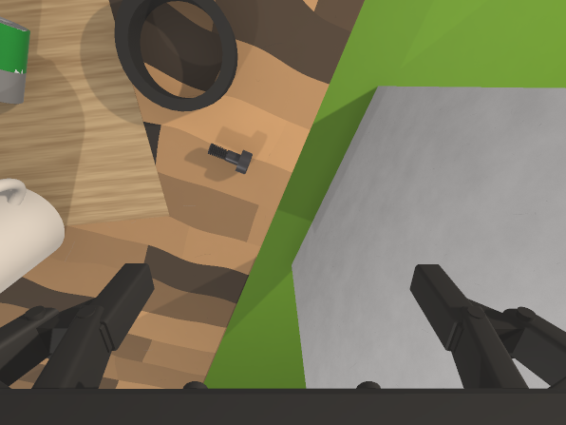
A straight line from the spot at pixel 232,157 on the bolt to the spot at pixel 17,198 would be 210 mm long.
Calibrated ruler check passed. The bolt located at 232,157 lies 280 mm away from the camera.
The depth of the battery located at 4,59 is 230 mm.
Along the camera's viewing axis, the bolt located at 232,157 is 280 mm out.
